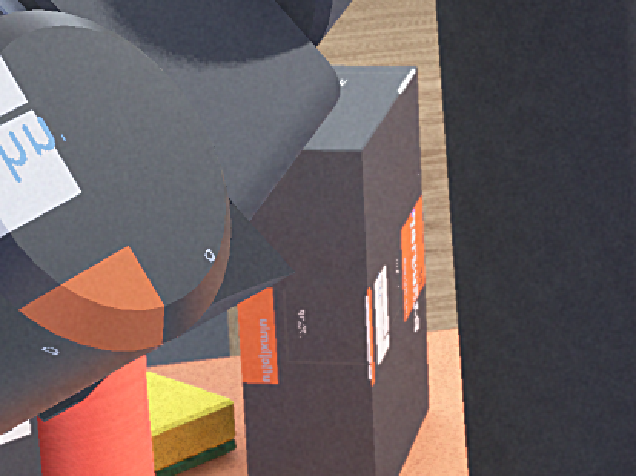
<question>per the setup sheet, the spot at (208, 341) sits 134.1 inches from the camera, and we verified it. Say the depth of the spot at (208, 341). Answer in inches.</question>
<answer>134.1</answer>
